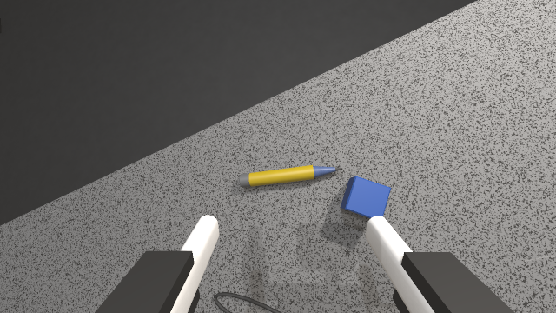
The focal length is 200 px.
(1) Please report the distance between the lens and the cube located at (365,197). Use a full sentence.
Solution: The z-distance from the camera to the cube located at (365,197) is 205 mm.
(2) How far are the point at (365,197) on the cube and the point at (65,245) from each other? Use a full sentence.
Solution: The straight-line distance between the point at (365,197) on the cube and the point at (65,245) is 422 mm.
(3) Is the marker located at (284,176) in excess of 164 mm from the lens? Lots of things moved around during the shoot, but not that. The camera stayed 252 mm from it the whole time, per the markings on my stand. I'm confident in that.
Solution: Yep.
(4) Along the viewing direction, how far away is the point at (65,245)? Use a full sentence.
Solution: The distance between the lens and the point at (65,245) is 301 mm.
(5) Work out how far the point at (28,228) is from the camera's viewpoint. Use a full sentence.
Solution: The distance from the camera to the point at (28,228) is 318 mm.
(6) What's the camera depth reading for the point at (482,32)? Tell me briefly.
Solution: The point at (482,32) sits 269 mm from the camera.
